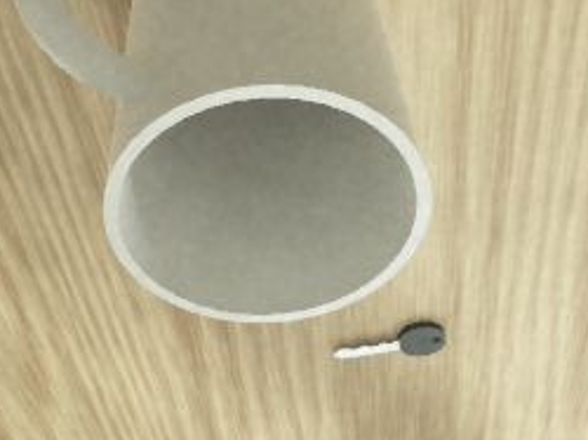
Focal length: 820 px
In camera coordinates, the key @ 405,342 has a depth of 39 cm.
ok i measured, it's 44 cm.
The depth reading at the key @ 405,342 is 44 cm.
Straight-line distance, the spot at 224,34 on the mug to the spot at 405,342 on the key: 27.8 cm.
